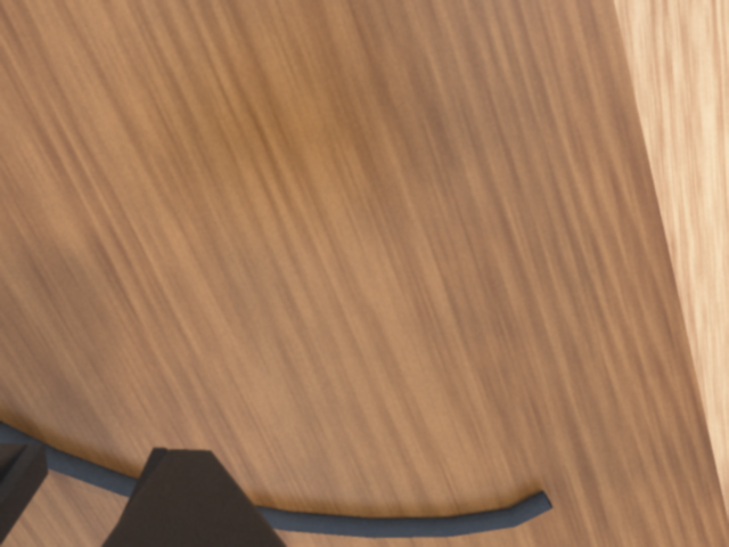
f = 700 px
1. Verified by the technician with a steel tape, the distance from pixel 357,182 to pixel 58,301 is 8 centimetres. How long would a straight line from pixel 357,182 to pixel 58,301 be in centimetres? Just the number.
8
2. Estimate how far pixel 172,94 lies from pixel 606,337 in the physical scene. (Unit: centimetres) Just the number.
12.1
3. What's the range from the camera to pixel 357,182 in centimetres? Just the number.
16.3
